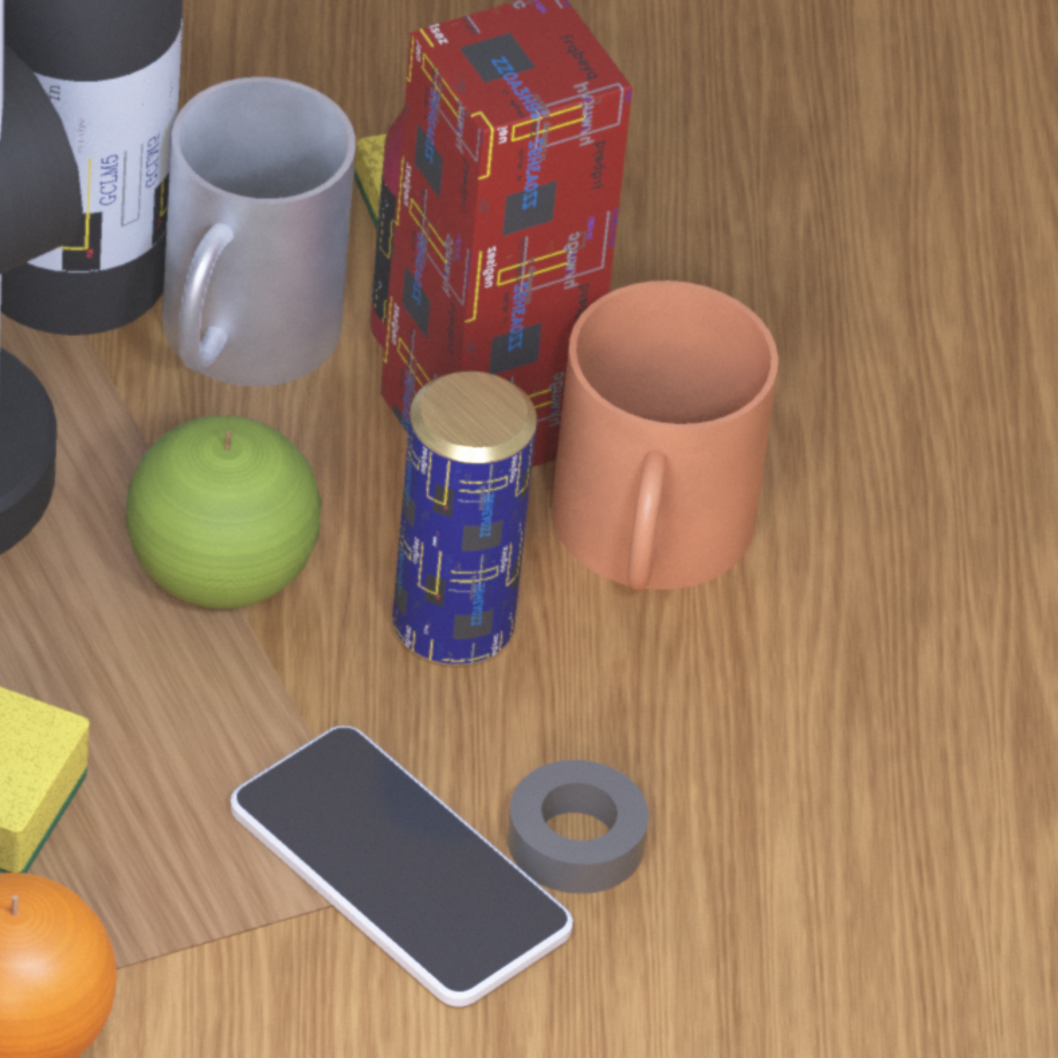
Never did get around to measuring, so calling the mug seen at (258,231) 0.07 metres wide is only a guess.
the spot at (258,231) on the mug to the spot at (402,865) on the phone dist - 0.31 metres
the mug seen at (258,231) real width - 0.08 metres
